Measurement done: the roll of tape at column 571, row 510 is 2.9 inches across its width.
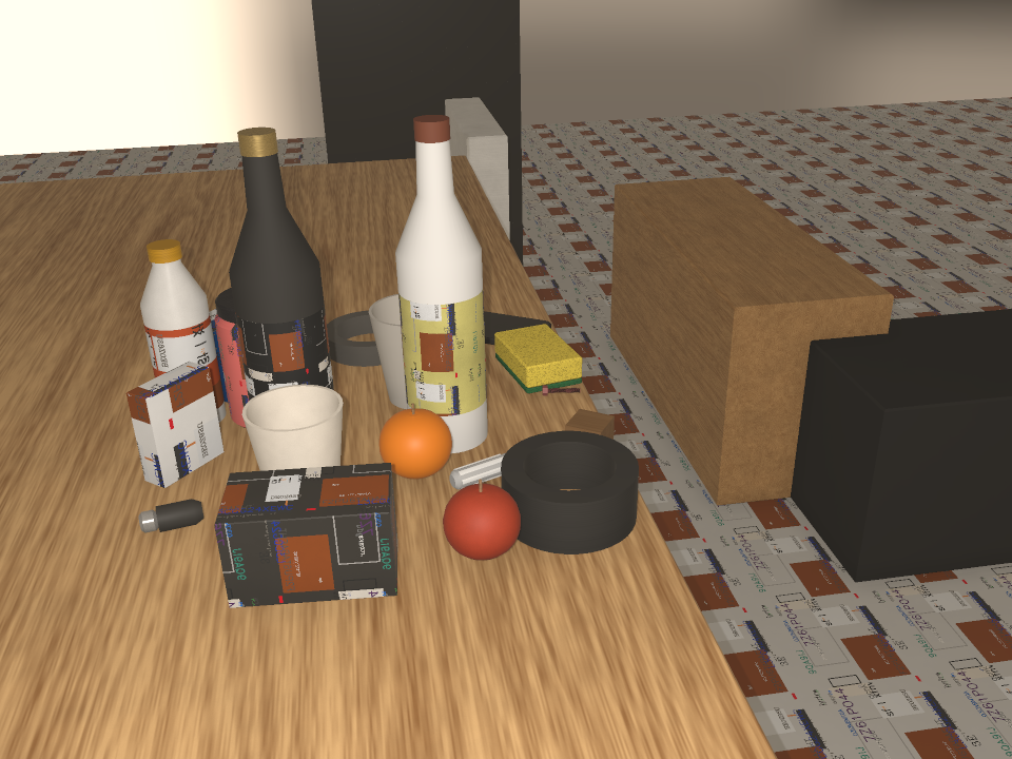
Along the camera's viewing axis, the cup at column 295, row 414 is 24.3 inches out.
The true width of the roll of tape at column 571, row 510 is 2.9 inches.
